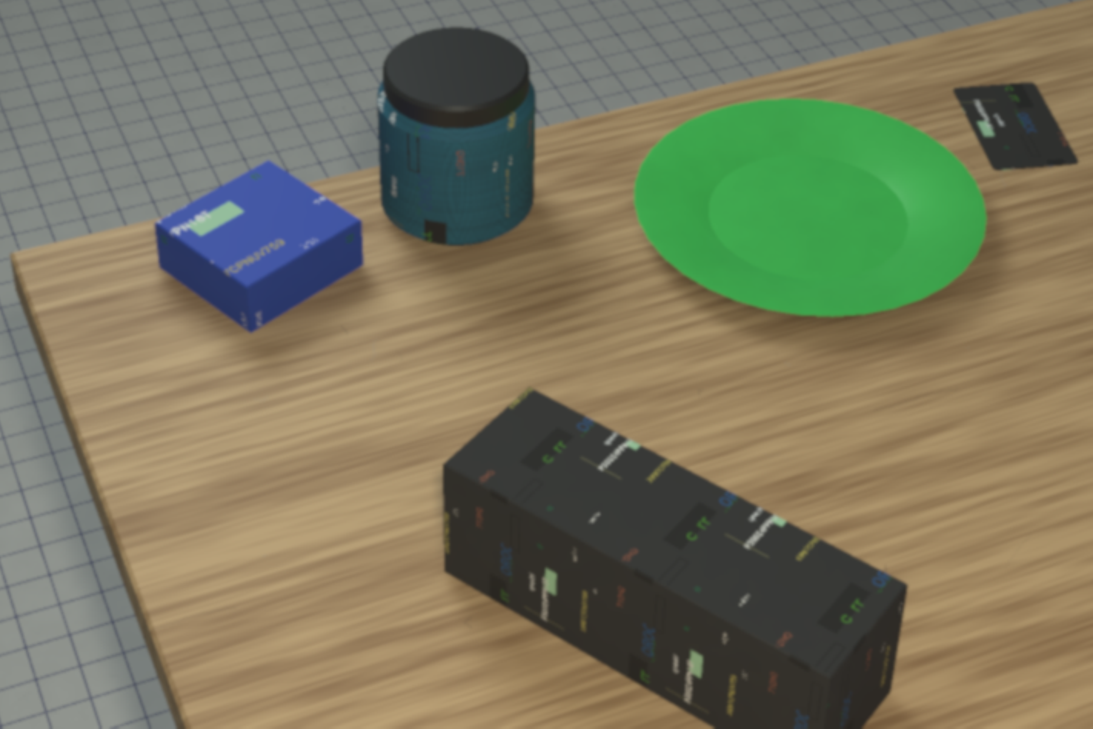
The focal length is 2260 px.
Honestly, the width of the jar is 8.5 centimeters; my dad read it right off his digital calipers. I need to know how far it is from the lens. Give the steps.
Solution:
True span = 8.5 cm (from the question)
Endpoints: (378, 136), (534, 136)
Apparent span = 534 − 378 = 156 px
Depth = focal length × true span / apparent span = 2260 × 8.5 / 156 = 123.1 cm
